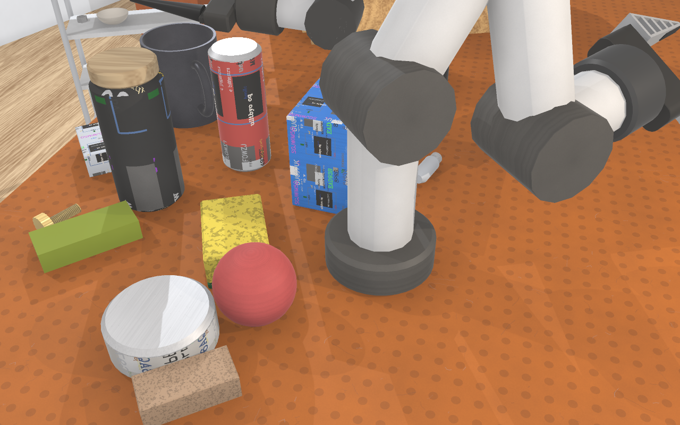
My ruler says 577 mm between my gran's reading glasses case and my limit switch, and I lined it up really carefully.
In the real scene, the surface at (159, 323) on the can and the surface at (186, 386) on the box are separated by 56 mm, point to point.
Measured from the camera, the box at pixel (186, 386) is 446 mm away.
